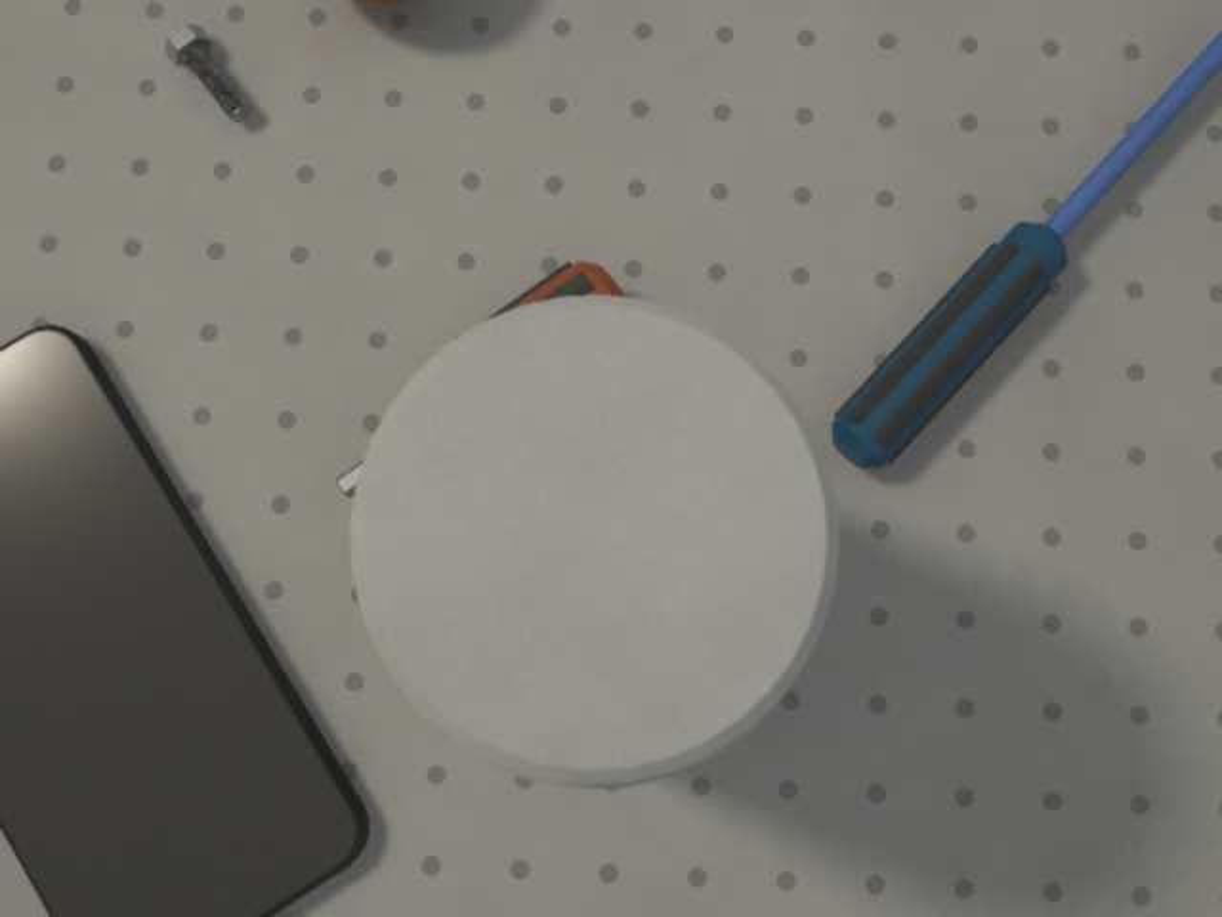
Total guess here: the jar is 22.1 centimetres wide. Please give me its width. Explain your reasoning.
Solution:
Distance ≈ 16.9 cm
Endpoints: (393, 675), (798, 405)
Span in pixels = √((798 − 393)² + (675 − 405)²) = 487 px
Focal length ≈ 1290 px
Real span = distance × span in pixels ÷ focal length = 16.9 × 487 ÷ 1290 = 6.4 cm
